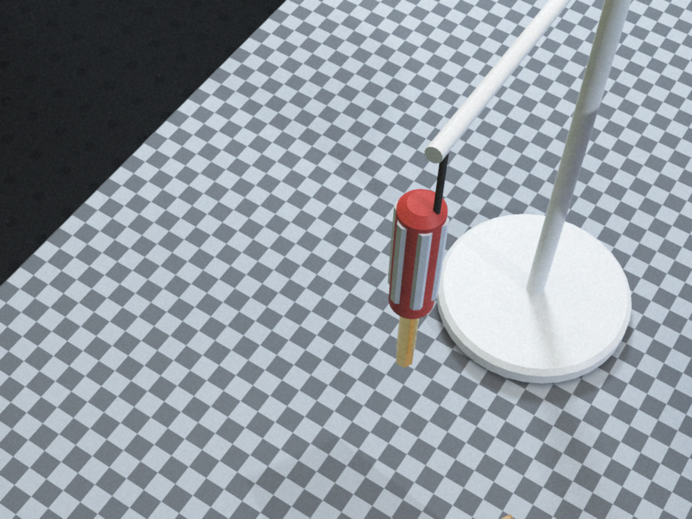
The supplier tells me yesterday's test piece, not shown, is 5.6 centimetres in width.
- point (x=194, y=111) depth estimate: 72 centimetres.
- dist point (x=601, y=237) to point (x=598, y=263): 3 centimetres.
